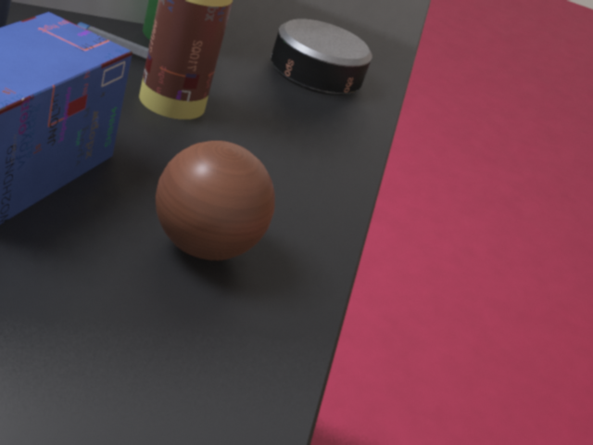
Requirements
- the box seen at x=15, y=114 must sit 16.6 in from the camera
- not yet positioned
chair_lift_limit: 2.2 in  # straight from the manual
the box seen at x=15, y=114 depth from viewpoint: 16.1 in
